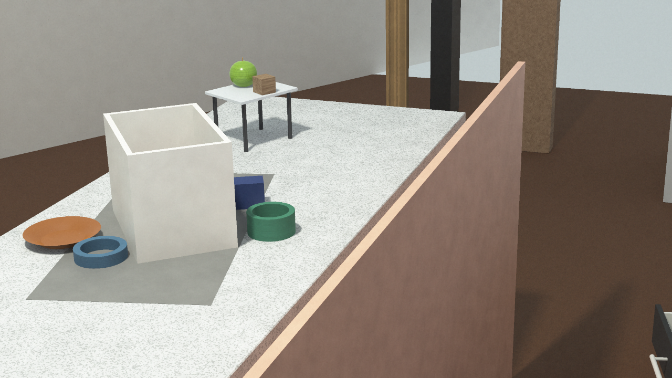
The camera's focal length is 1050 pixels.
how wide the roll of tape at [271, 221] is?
0.1 meters

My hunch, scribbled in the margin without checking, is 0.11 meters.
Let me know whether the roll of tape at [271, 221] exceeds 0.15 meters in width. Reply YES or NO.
NO

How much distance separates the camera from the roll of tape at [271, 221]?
2.1 meters

